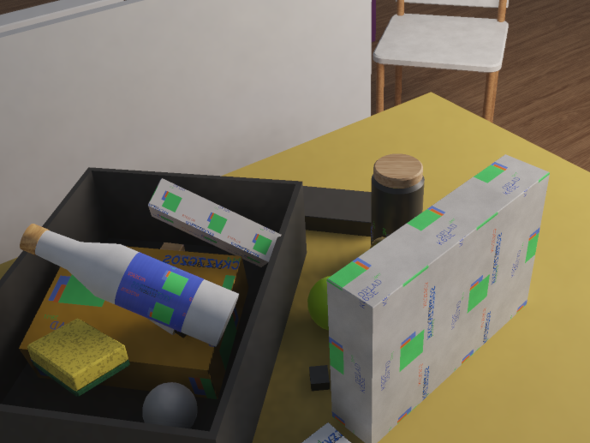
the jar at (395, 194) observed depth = 884 mm
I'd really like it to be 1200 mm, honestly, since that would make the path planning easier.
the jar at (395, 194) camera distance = 884 mm
